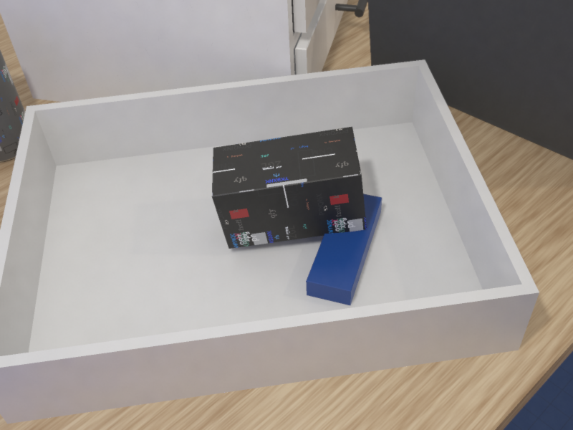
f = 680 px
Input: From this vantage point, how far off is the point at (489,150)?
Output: 70.9 centimeters
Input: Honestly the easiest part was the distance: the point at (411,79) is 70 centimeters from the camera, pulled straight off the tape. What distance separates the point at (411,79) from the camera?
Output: 70 centimeters
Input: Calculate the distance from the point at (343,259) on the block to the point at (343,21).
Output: 42.4 centimeters
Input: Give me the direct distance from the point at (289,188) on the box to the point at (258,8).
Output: 19.4 centimeters
